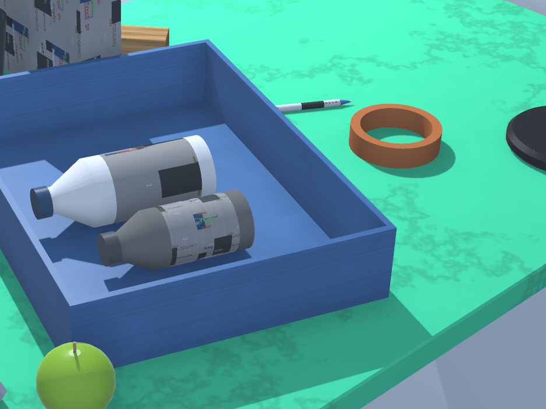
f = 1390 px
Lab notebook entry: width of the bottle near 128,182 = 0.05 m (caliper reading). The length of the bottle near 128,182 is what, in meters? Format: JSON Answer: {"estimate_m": 0.14}
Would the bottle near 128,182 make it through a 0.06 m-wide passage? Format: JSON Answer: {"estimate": true}
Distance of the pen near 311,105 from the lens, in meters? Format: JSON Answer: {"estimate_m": 1.18}
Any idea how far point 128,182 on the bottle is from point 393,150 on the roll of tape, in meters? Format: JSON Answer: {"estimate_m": 0.23}
